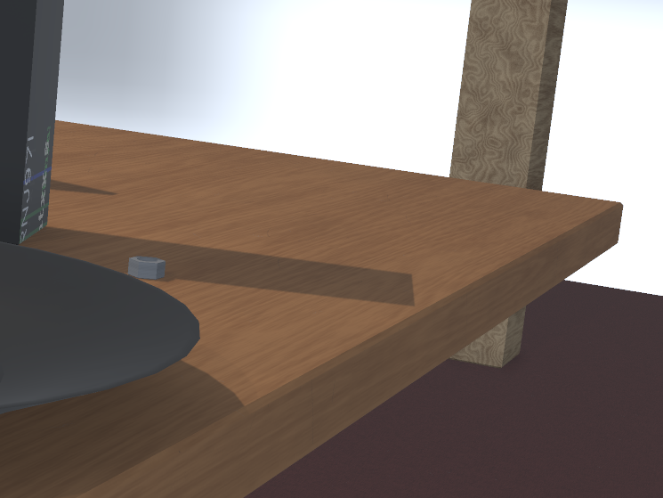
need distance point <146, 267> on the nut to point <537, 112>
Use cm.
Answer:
Approximately 299.1cm.
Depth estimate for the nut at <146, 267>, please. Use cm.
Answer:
It's roughly 64.4cm from the lens.
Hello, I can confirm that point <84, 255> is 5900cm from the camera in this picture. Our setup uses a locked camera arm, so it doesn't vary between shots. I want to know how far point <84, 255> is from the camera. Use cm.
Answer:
About 68.2cm, going by the photo. Is 5900cm a typo?
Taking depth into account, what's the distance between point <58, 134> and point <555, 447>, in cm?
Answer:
My estimate is 205.5cm.
